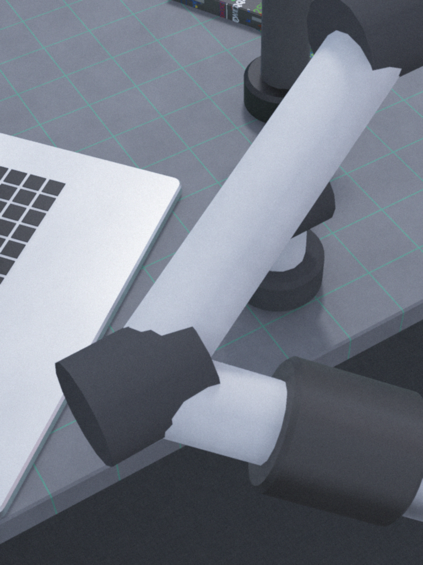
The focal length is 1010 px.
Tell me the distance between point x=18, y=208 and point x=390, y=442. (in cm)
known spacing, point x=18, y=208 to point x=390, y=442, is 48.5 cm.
48.5 cm
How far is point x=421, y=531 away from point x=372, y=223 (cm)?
88.9 cm
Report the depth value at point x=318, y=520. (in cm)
163.1 cm
